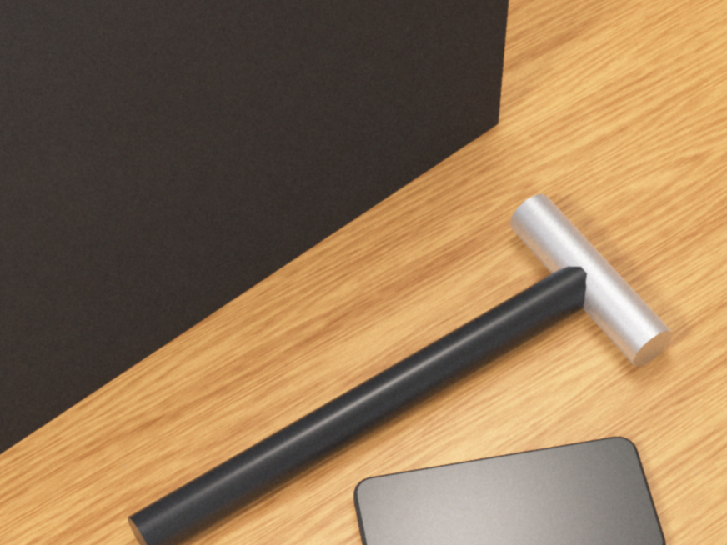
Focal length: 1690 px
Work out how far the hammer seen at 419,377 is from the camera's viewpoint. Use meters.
Around 0.872 m.
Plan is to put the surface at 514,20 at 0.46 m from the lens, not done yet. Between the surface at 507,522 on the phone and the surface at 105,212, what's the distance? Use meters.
Around 0.25 m.
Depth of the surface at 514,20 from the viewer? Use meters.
Around 1.049 m.
